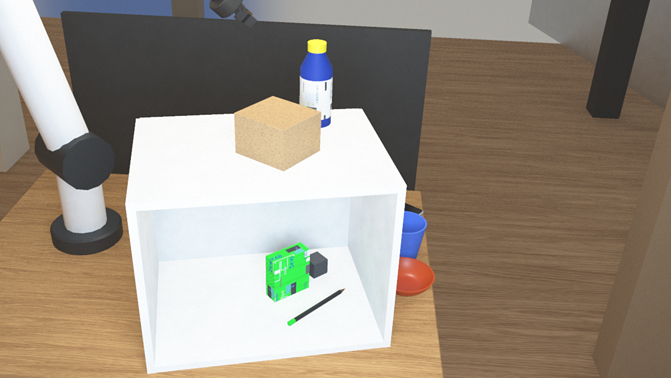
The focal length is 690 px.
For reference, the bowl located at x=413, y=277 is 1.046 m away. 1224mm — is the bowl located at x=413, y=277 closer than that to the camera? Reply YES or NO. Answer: YES
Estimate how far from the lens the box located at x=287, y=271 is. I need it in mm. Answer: 962mm
